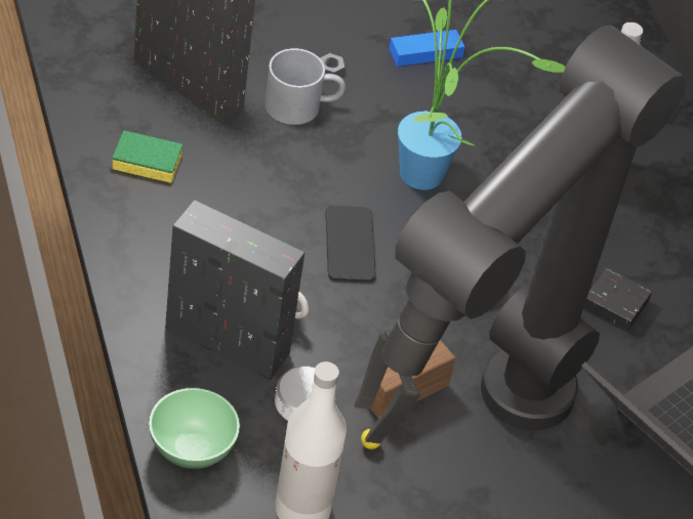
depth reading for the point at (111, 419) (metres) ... 3.92
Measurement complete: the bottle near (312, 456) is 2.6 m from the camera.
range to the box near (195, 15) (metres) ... 3.11
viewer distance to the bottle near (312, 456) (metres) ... 2.6
